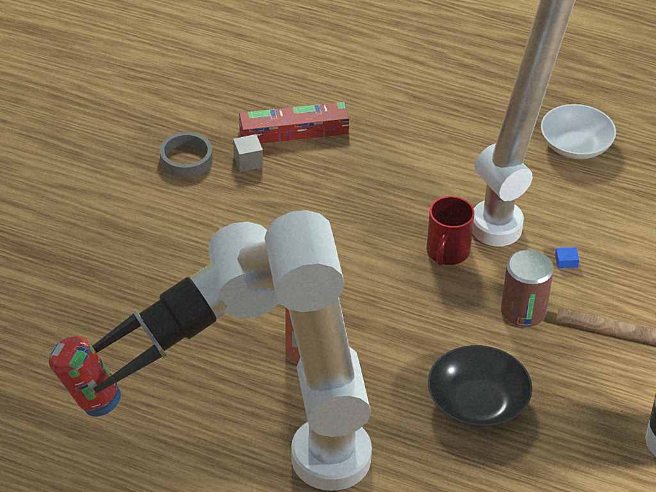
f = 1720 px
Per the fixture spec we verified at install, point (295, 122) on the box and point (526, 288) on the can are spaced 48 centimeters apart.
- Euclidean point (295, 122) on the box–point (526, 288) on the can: 48 centimeters
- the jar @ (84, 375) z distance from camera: 190 centimeters
